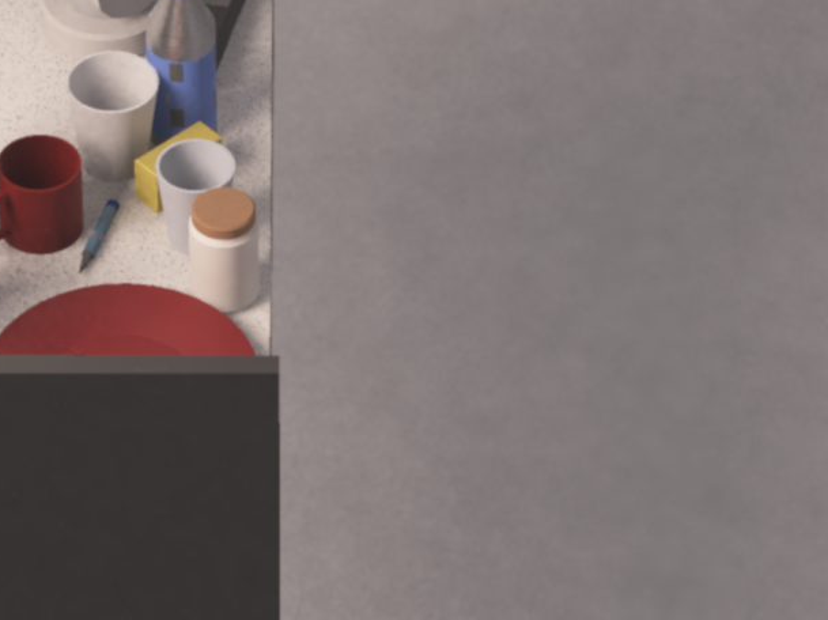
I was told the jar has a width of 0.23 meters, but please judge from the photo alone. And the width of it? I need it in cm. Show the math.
Depth ≈ 530.9 cm
Edges: (189, 250), (257, 250)
Size in the image = 257 - 189 = 68 px
Focal length ≈ 5940 px
Actual size = depth * size in the image / focal length = 530.9 * 68 / 5940 = 6.1 cm
